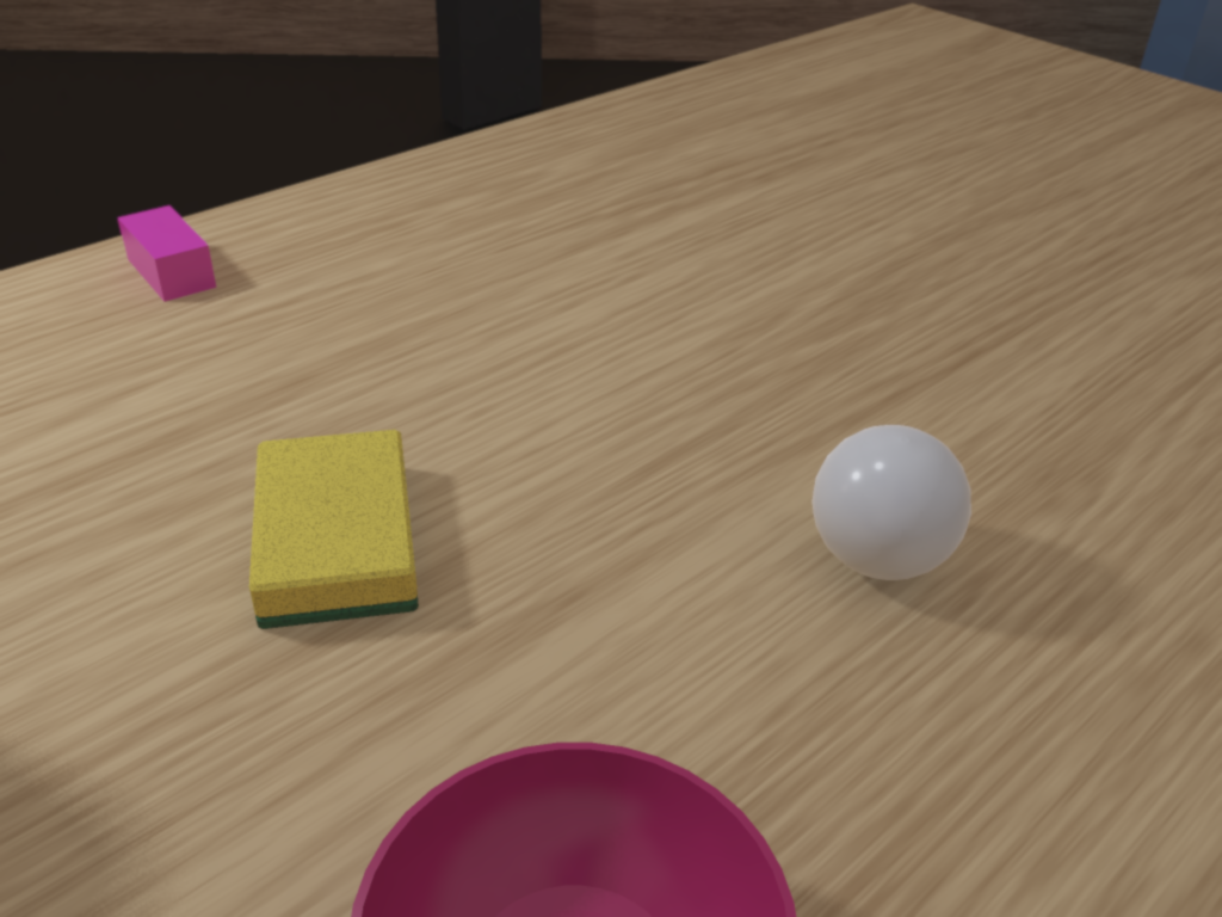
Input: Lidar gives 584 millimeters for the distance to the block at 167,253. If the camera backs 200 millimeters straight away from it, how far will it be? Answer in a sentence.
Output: That comes to 784 millimeters.
